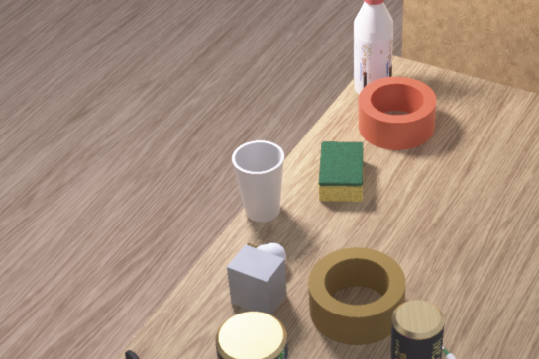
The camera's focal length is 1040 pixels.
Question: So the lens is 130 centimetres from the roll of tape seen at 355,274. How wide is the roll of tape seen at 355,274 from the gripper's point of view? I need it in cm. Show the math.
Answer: Distance from the camera = 130.0 cm (given)
Edge pixels: (309, 296), (404, 296)
Apparent size = 404 - 309 = 95 px
True size = distance from the camera * apparent size / focal length = 130.0 * 95 / 1040 = 11.9 cm
